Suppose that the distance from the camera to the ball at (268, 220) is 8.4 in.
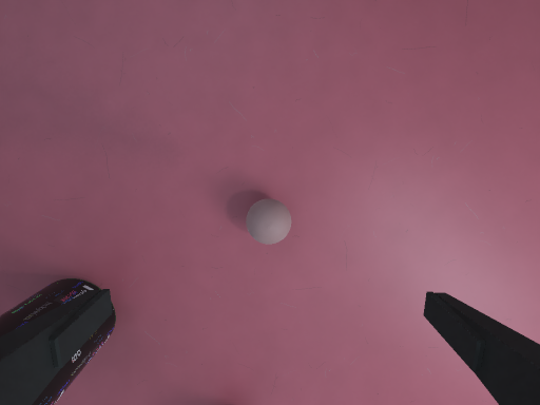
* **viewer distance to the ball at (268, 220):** 8.4 in
